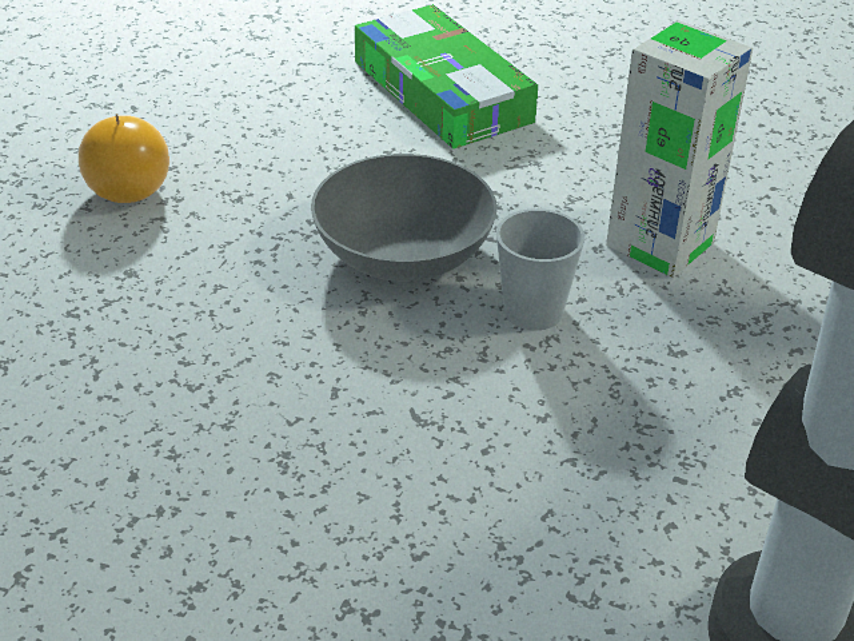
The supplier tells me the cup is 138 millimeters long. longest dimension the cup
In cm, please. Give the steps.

Real span = 13.8 cm (given)
There's nothing to calculate: the length is 13.8 cm.
